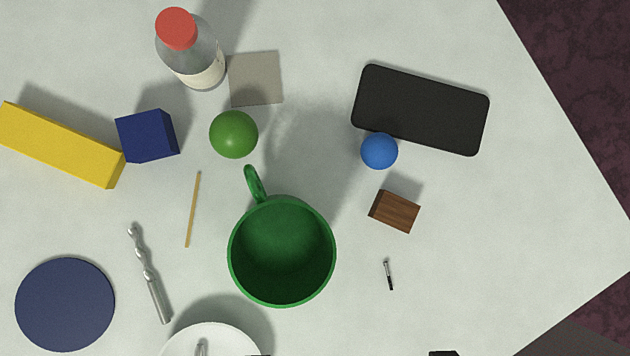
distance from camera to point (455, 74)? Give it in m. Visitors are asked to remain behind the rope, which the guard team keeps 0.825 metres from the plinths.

0.478 metres.

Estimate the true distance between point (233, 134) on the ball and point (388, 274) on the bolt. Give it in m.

0.223 metres.

